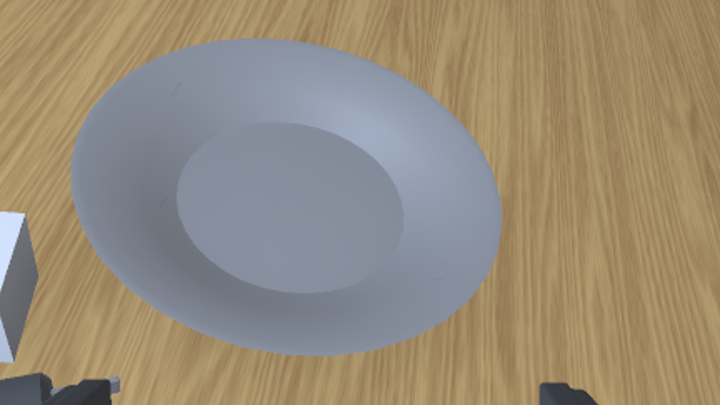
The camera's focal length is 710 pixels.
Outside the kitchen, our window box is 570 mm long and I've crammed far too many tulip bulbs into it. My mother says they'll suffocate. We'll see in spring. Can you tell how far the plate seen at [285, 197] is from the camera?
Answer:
263 mm.
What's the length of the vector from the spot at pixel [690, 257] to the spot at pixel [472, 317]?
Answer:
111 mm.
